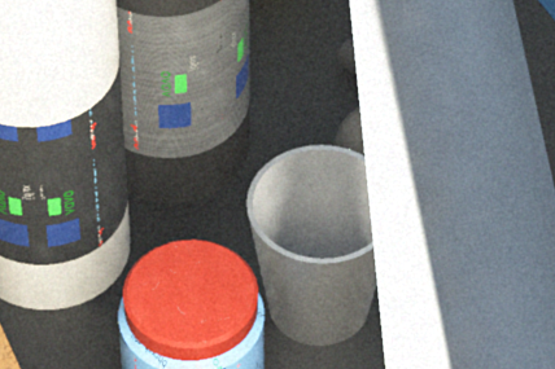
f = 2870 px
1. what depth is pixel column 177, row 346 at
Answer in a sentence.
The z-distance from the camera to pixel column 177, row 346 is 1.38 m.
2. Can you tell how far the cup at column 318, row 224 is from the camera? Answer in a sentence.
The camera is separated from the cup at column 318, row 224 by 1.54 m.
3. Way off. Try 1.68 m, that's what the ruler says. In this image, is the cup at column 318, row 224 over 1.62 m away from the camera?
yep
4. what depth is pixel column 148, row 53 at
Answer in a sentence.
The distance between the lens and pixel column 148, row 53 is 1.63 m.
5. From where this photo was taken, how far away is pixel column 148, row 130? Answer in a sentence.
The camera is separated from pixel column 148, row 130 by 1.68 m.
